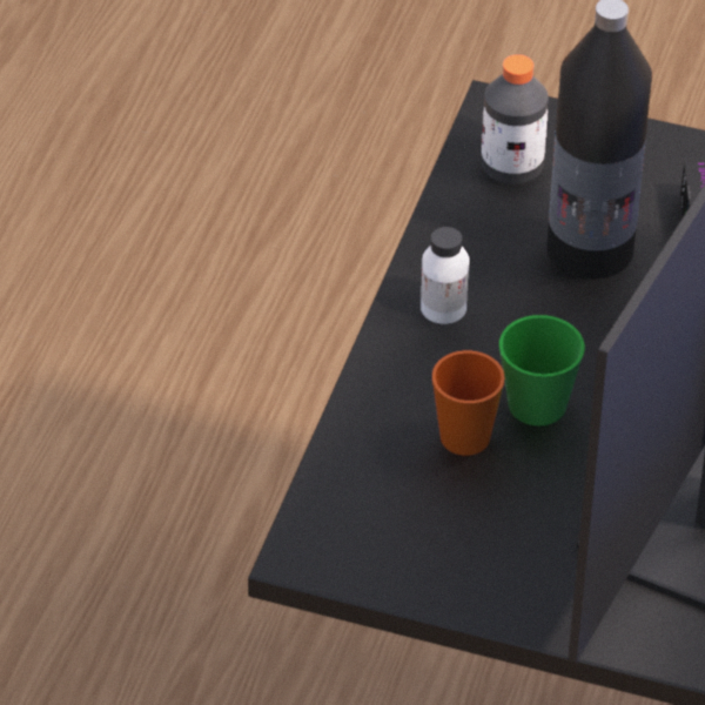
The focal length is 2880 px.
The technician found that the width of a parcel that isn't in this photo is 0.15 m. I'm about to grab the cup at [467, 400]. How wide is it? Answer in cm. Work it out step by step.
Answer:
Distance from the camera: about 266.2 cm
Edge pixels: (436, 403), (498, 403)
Span in pixels = 498 - 436 = 62 px
True span = distance from the camera * span in pixels / focal length = 266.2 * 62 / 2880 = 5.7 cm
